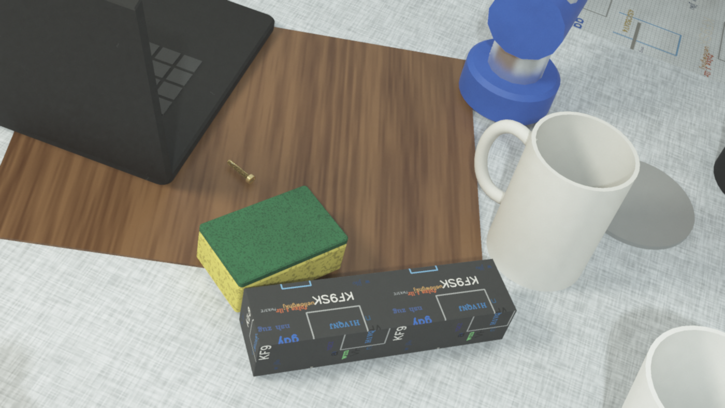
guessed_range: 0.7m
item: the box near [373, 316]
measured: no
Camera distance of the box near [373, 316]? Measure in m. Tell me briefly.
Measured from the camera, the box near [373, 316] is 0.621m away.
